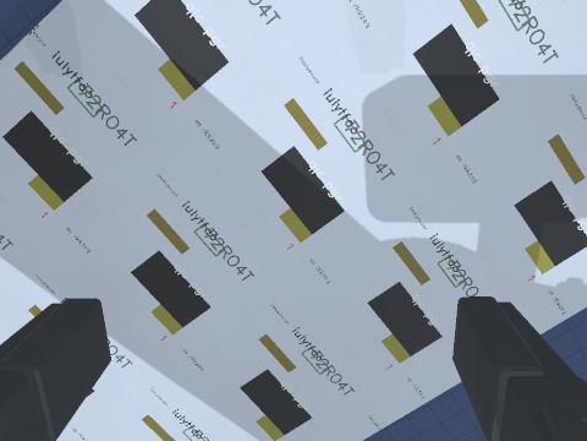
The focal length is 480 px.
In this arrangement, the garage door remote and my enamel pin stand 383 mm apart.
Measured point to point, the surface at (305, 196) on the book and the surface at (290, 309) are 39 mm apart.
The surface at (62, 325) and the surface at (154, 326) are 73 mm apart.
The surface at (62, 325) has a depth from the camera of 94 mm.
